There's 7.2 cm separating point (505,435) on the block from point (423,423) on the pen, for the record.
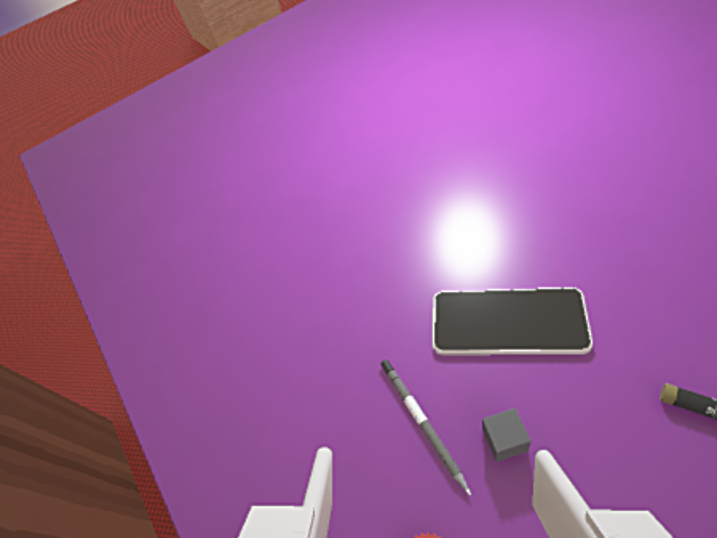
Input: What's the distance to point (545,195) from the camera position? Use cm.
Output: The depth is 53.7 centimeters.
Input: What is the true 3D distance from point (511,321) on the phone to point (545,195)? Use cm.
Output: I get 18.2 centimeters.
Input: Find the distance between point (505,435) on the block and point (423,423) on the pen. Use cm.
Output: I get 7.2 centimeters.
